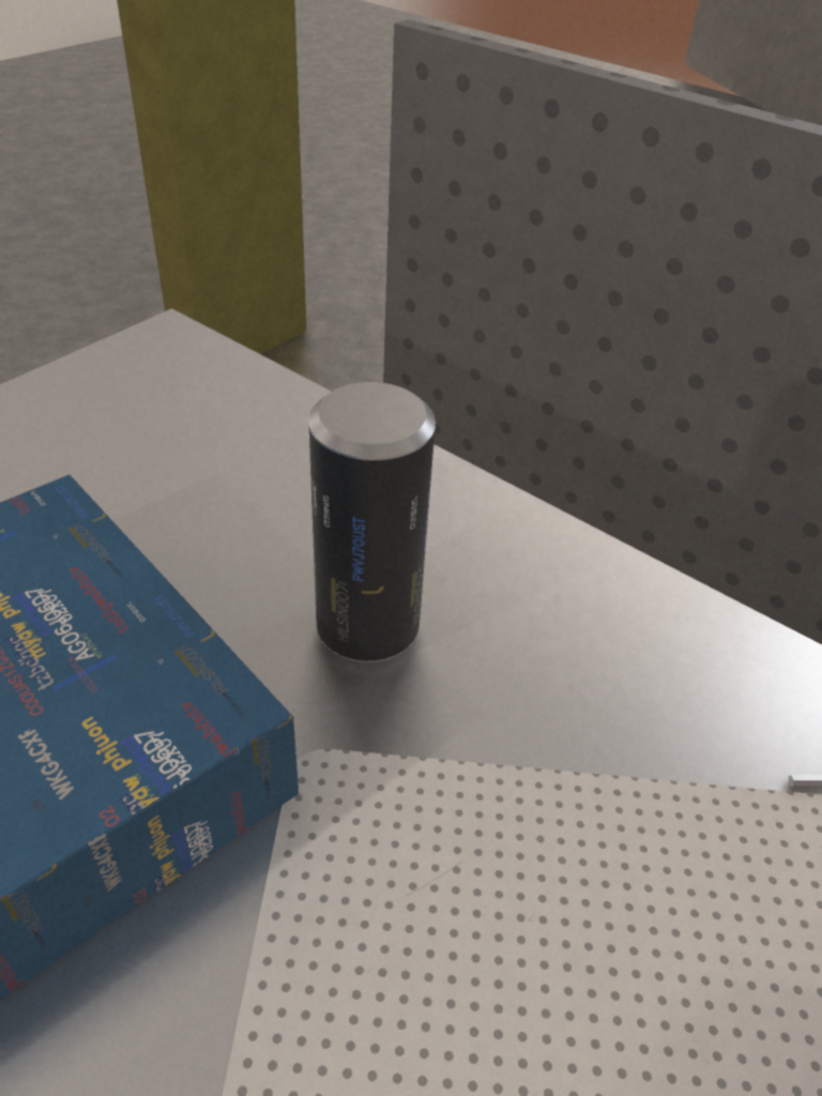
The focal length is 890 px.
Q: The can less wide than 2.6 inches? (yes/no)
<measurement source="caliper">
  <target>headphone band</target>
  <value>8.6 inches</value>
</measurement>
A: Yes
